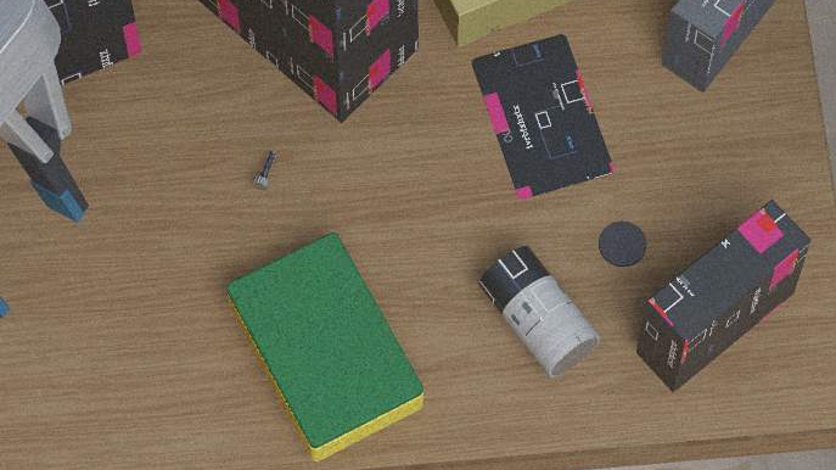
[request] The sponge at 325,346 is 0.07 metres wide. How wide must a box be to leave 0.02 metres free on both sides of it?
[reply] 0.11 metres.
